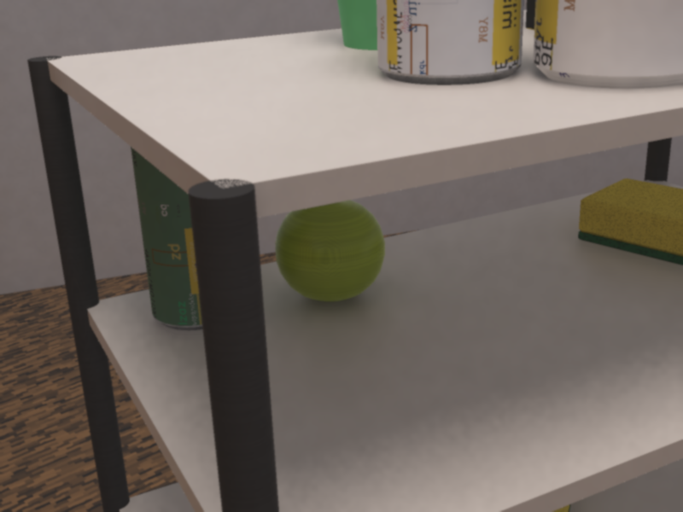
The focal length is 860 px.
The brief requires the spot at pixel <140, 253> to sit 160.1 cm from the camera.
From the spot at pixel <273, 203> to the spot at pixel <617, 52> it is 17.3 cm.
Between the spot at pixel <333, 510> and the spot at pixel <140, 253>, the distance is 389.2 cm.
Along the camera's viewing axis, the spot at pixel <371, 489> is 36.2 cm out.
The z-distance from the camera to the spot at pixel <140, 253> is 412.1 cm.
